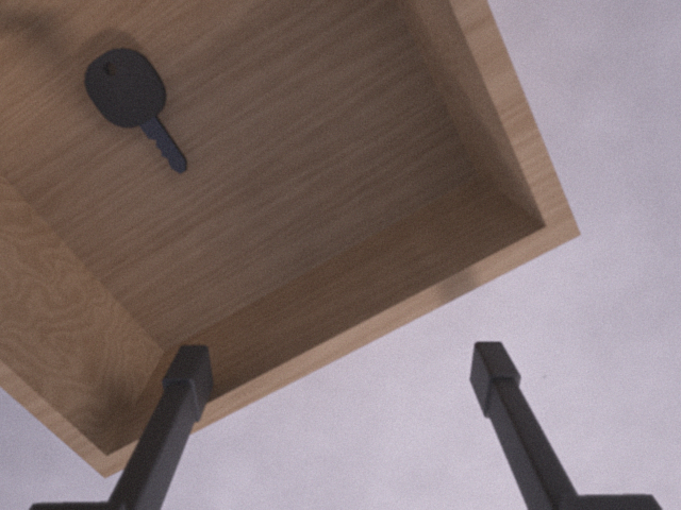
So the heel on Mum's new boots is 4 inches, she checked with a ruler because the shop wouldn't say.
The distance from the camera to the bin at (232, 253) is 7 inches.
